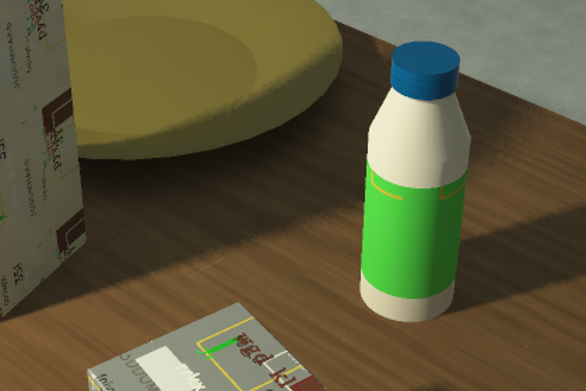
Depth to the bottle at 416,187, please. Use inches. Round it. 22
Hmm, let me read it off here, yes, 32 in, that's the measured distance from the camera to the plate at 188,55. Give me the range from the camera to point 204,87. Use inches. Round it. 31
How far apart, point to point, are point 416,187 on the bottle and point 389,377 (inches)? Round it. 4
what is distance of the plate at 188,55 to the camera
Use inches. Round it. 32
